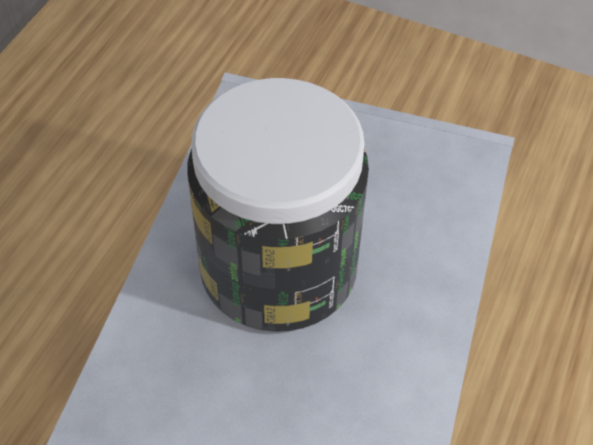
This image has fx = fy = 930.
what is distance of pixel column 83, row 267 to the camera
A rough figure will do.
79cm
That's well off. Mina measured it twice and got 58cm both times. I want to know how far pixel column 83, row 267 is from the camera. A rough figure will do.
58cm
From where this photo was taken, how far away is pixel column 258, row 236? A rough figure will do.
31cm
